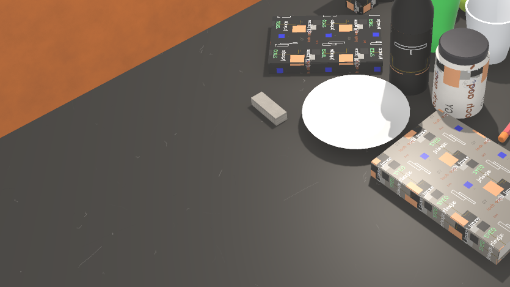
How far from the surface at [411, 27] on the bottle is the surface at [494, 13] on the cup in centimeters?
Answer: 20.7cm
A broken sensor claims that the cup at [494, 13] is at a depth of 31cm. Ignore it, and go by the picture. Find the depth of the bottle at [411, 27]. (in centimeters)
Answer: 108.3cm
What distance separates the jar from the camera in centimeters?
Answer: 106.3cm
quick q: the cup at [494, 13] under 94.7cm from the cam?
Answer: no
